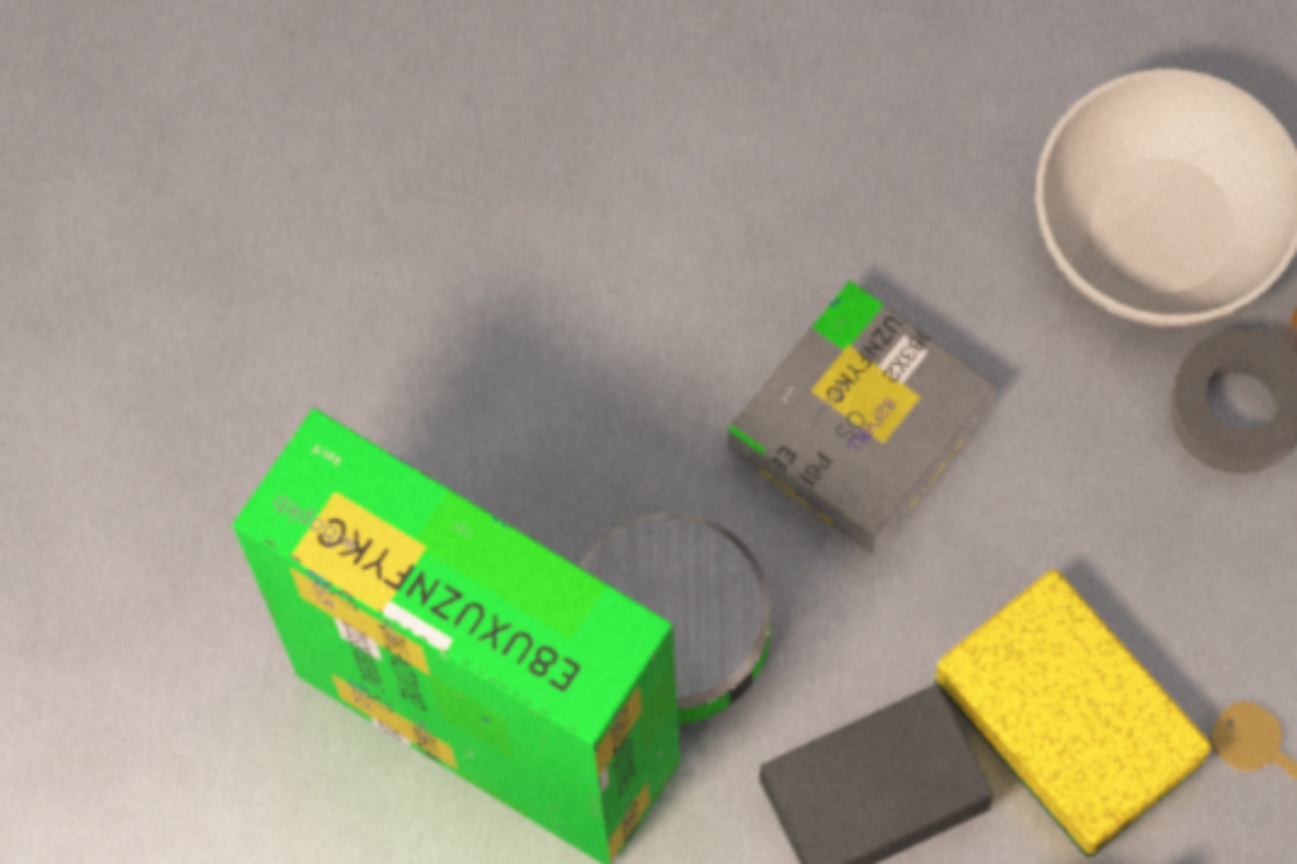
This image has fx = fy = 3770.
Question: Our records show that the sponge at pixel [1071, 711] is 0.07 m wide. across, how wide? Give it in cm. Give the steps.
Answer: Physical span = 7.0 cm (your figure)
No estimate is needed, so the answer is 7.0 cm.
